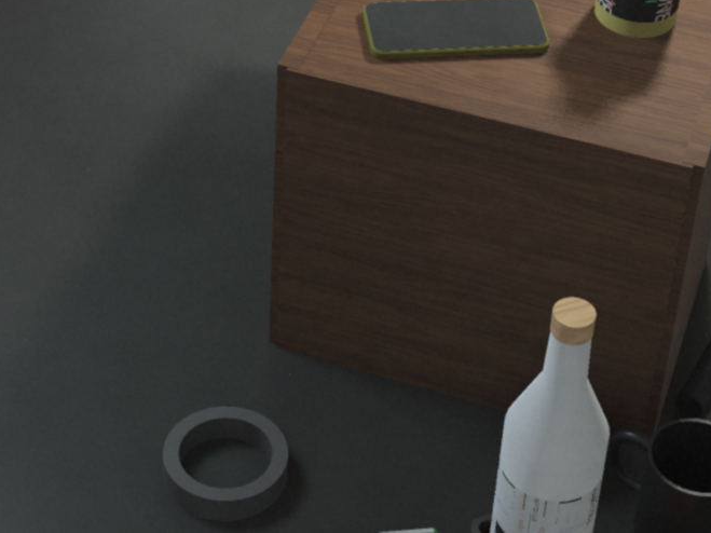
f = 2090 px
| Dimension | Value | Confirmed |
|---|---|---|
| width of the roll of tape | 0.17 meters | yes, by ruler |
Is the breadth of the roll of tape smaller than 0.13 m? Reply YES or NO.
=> NO
